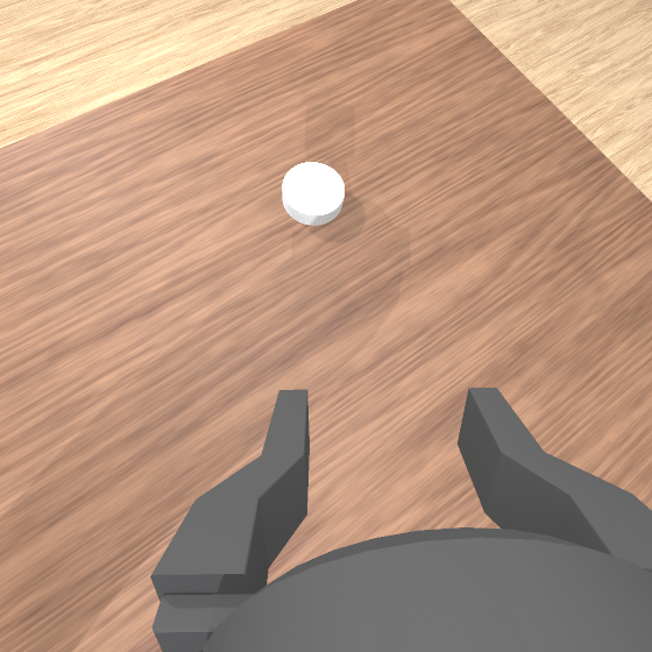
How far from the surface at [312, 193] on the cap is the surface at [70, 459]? roughly 11.8 inches
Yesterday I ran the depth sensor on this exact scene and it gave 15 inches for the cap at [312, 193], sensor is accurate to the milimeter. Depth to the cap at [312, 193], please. 15 inches from the camera.
